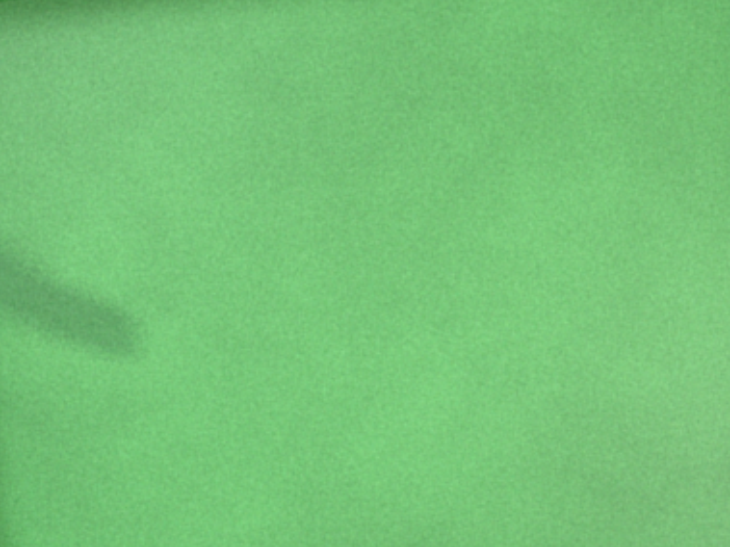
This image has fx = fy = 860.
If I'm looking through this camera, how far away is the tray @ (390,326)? I'd say 8.1 inches.
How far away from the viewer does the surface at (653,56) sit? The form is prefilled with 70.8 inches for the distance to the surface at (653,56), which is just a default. Estimated at 7.9 inches.
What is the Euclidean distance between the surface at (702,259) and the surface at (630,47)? approx 2 inches
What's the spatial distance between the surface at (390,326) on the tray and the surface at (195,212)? Close to 2.1 inches.
